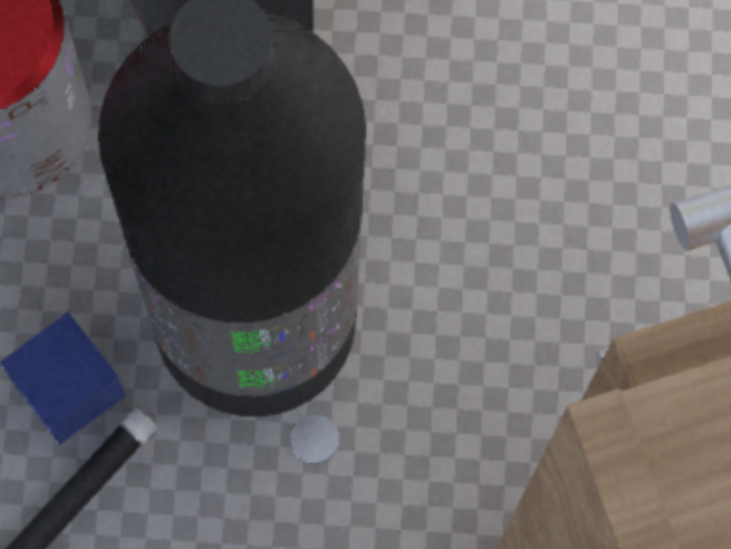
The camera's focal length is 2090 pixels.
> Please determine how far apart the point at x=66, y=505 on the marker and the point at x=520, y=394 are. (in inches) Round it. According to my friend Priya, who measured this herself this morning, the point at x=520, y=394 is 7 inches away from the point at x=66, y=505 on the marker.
7 inches
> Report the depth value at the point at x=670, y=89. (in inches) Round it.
33 inches
